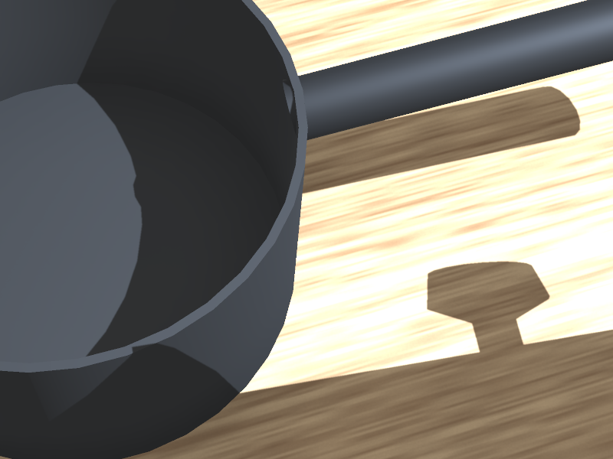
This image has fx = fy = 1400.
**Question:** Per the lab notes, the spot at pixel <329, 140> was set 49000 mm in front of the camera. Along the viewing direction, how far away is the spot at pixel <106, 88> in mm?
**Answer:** approx. 573 mm

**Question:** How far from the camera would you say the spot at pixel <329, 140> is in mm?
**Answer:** 49000 mm can't be right. It looks like about 569 mm.

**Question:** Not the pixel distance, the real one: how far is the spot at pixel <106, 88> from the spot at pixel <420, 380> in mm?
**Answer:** approx. 176 mm

